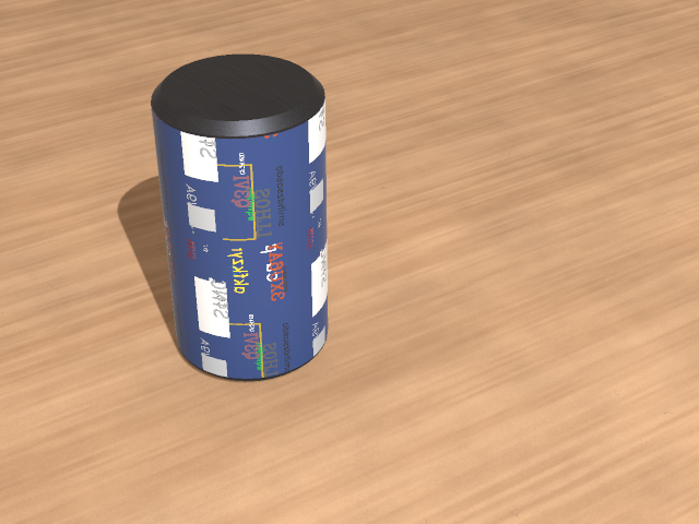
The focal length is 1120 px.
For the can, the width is 6.3 cm.
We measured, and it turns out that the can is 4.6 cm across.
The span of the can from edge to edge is 4.6 cm.
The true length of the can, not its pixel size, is 9.6 cm.
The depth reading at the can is 30.4 cm.
